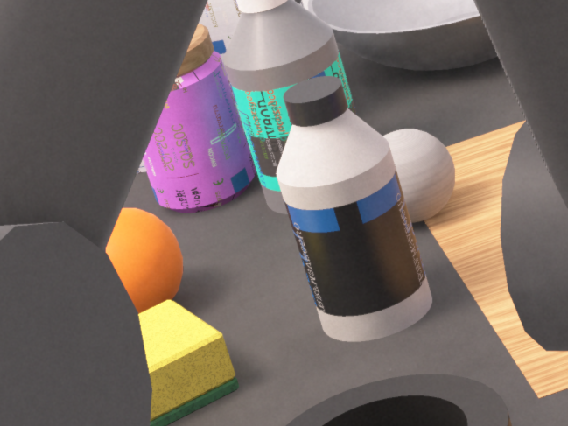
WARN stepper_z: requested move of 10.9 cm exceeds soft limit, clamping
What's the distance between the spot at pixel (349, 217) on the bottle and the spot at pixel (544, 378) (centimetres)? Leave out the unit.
13.1
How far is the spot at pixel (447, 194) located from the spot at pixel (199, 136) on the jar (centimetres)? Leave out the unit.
16.5
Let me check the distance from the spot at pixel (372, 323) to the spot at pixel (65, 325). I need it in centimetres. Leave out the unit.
70.1
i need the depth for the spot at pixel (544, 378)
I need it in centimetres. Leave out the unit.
122.1
